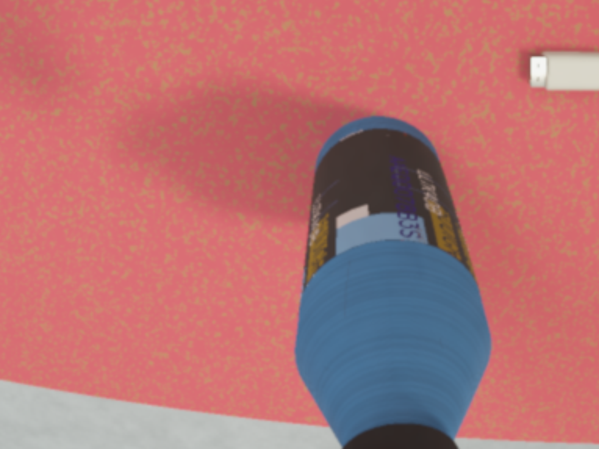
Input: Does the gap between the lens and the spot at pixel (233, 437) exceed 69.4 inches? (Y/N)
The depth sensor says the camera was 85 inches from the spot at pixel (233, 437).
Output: Y
